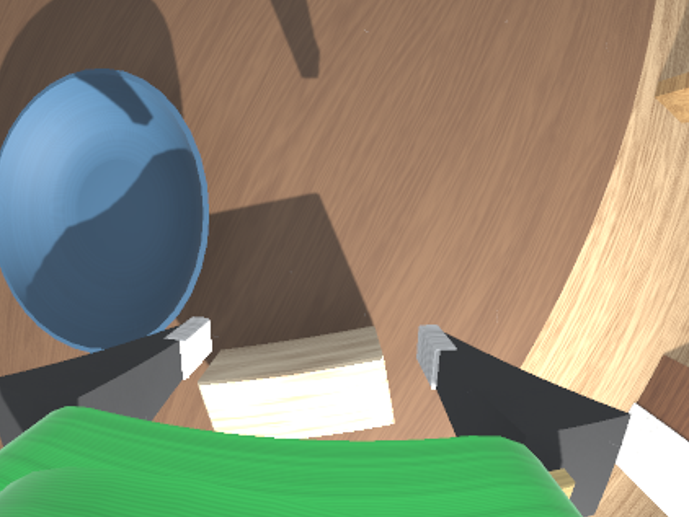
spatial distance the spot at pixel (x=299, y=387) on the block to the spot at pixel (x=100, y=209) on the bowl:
16.4 centimetres
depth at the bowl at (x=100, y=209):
21.3 centimetres
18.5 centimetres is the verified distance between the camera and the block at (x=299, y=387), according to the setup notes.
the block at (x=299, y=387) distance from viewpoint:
18.5 centimetres
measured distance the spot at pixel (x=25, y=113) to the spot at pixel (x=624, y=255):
135.9 centimetres
